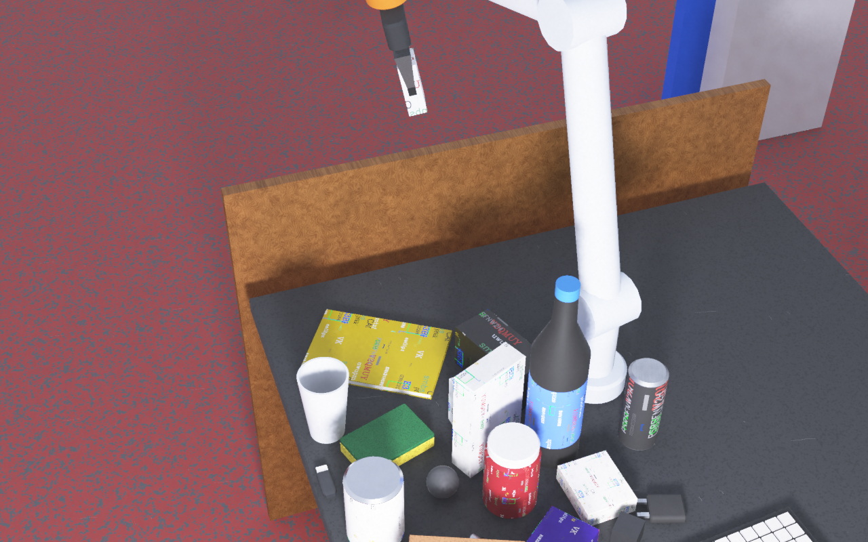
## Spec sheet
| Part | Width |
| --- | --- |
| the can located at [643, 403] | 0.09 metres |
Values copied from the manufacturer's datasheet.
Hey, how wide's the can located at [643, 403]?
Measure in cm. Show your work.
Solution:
True size: about 9.0 cm, as given
So the width is 9.0 cm.
